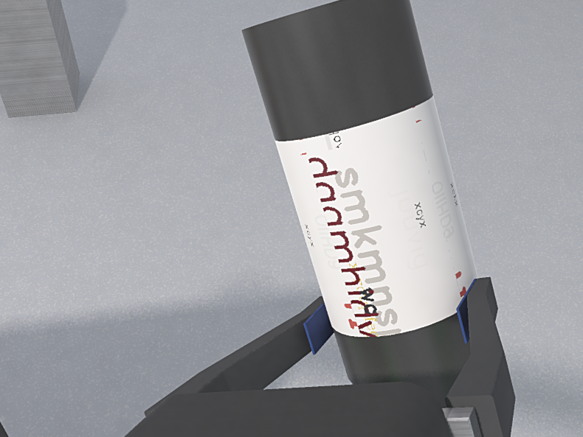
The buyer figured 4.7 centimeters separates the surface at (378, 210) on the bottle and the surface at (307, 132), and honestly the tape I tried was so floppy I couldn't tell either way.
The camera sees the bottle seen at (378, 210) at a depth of 26.6 centimeters.
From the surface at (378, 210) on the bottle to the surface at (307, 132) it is 3.6 centimeters.
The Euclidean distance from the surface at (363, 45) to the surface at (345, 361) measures 12.1 centimeters.
